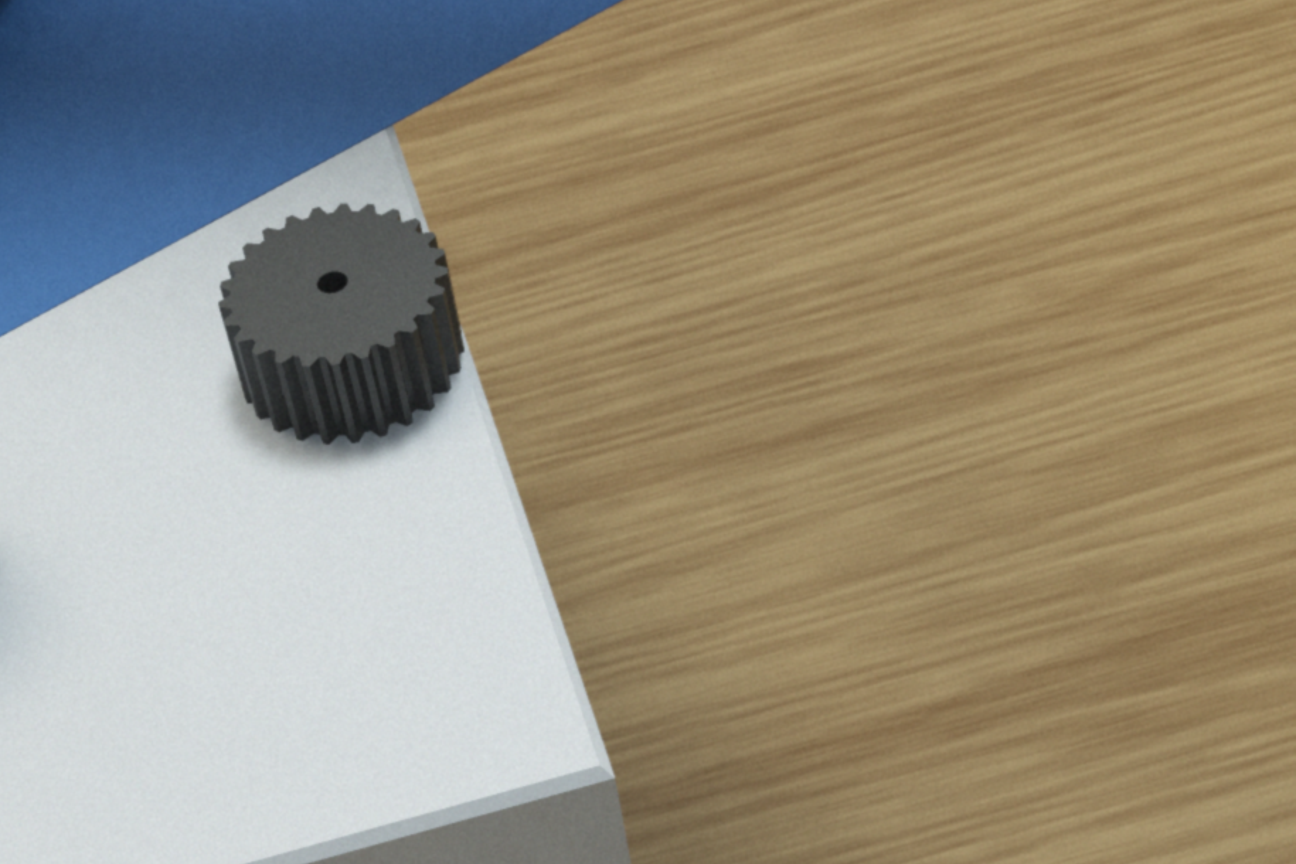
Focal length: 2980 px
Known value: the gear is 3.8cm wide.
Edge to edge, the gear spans 3.8cm.
